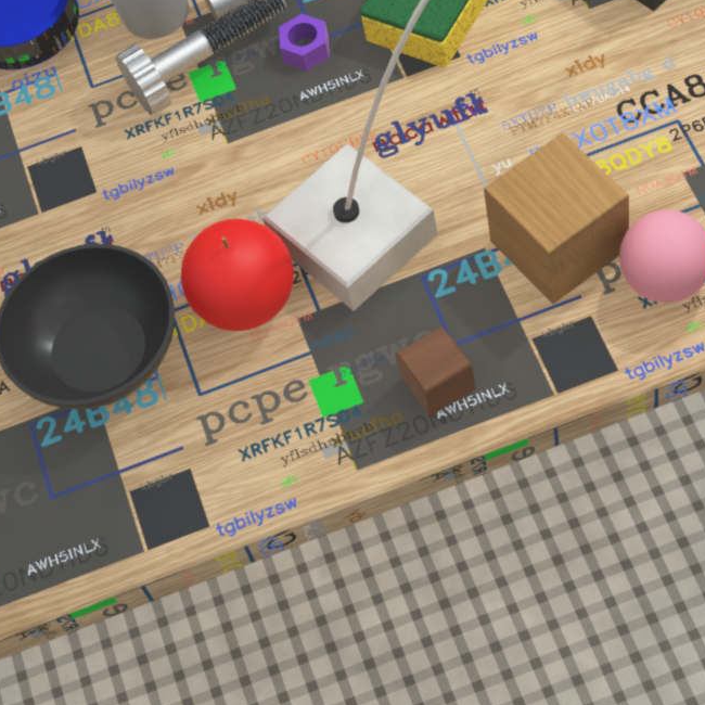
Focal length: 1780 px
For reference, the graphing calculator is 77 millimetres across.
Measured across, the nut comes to 33 millimetres.
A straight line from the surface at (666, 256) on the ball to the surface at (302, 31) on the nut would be 330 millimetres long.
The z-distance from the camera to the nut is 1245 millimetres.
